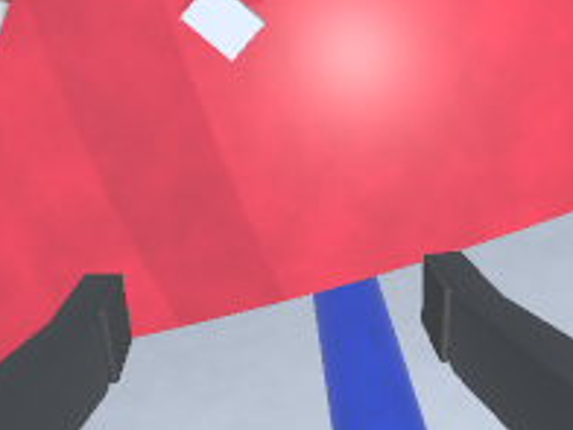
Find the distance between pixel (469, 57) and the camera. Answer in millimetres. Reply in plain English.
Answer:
About 394 mm.
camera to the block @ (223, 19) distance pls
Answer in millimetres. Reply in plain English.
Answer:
Somewhere near 365 mm.
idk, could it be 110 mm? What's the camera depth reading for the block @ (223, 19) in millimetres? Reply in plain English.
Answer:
Roughly 365 mm.
